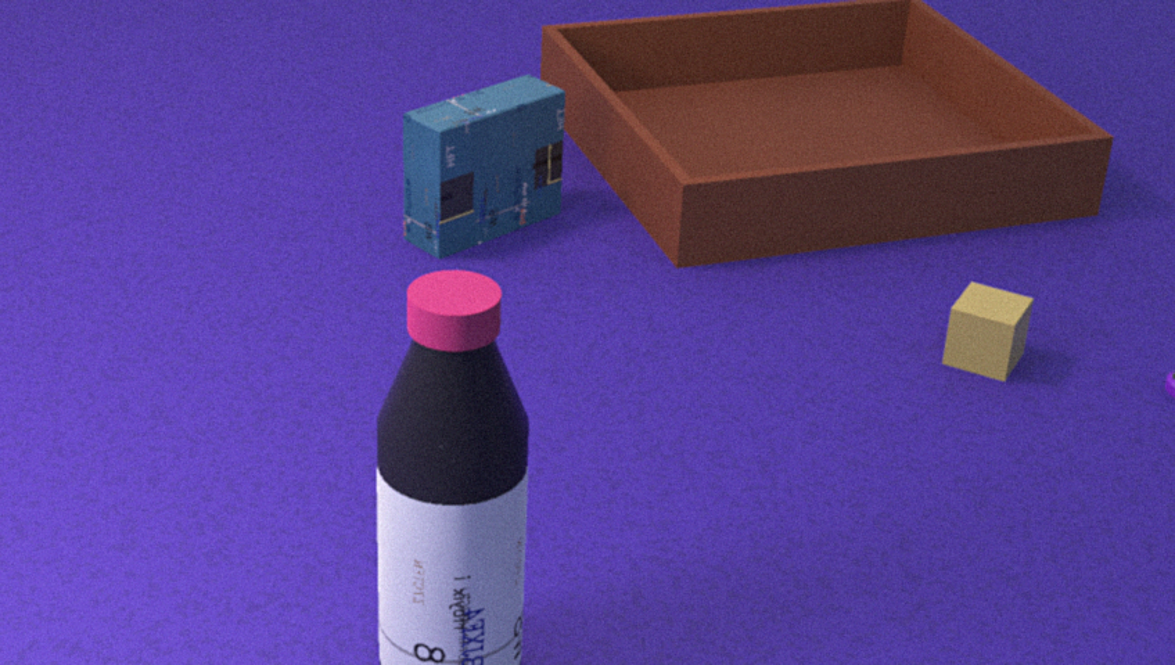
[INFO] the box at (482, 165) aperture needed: 9.2 cm
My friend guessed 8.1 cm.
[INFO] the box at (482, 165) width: 9.2 cm
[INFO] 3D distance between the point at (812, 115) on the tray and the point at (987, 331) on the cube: 30.4 cm
